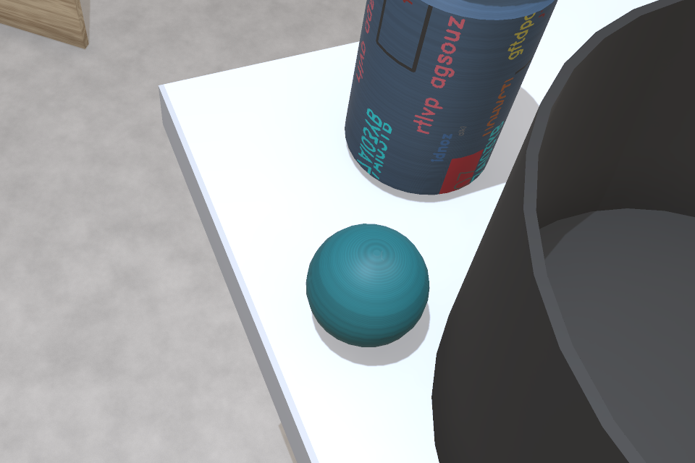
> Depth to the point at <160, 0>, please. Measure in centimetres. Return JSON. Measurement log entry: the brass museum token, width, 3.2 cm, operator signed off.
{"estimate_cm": 141.9}
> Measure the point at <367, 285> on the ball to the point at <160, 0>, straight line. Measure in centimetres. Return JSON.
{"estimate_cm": 129.7}
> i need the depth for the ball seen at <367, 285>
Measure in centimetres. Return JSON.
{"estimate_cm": 24.9}
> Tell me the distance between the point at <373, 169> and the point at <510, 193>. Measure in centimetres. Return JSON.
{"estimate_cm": 12}
